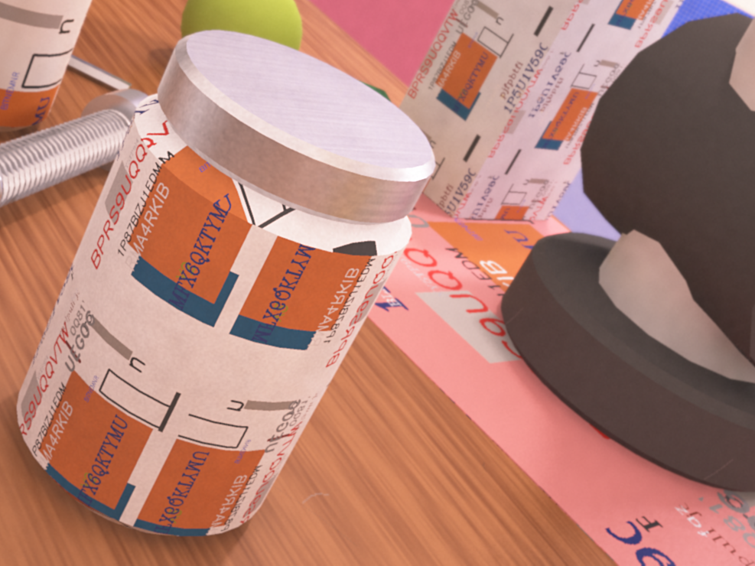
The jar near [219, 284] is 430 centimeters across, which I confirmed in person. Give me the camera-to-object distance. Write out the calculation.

430 centimeters can't be right, so I'll go by the picture.
Physical span ~ 6.9 cm
Edges: (83, 236), (350, 345)
Span in the image = sqrt((350 - 83)**2 + (345 - 236)**2) = 288 px
Focal length ~ 1160 px
Depth = focal length * physical span / span in the image = 1160 * 6.9 / 288 = 27.8 cm
